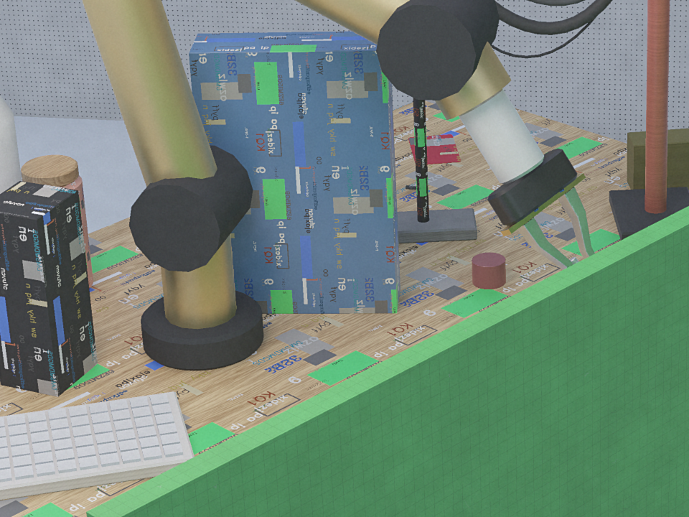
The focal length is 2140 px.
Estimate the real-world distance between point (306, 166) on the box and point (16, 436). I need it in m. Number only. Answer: 0.4
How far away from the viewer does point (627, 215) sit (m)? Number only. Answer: 2.33
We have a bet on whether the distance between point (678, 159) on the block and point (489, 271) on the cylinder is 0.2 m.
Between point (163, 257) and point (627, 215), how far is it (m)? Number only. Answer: 0.56
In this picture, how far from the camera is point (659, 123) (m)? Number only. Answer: 2.28
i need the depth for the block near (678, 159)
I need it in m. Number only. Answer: 2.4
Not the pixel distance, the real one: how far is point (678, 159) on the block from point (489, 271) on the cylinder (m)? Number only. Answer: 0.32
